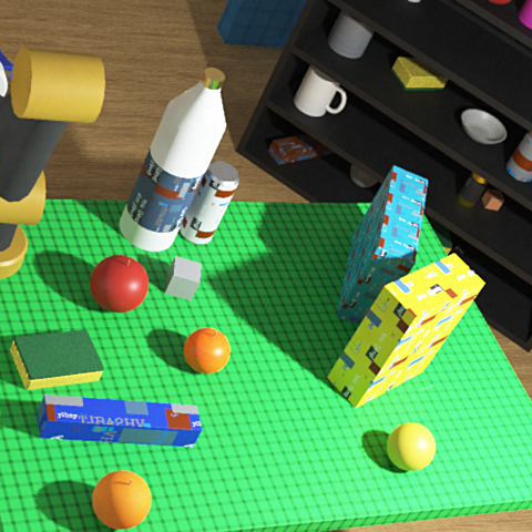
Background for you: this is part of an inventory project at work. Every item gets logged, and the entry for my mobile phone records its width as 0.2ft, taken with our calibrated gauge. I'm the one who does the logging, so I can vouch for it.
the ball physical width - 0.2ft
